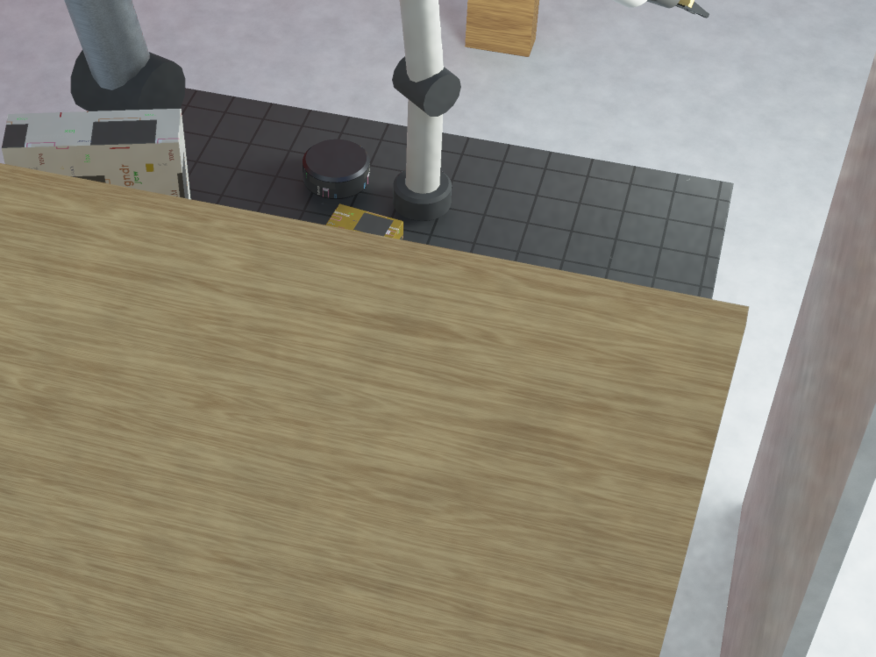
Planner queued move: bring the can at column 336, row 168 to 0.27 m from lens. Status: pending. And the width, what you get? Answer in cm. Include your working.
Distance from the camera: about 187.2 cm
Edge pixels: (302, 169), (369, 169)
Span in pixels = 369 - 302 = 67 px
Focal length: about 1500 px
Actual span = distance from the camera * span in pixels / focal length = 187.2 * 67 / 1500 = 8.4 cm
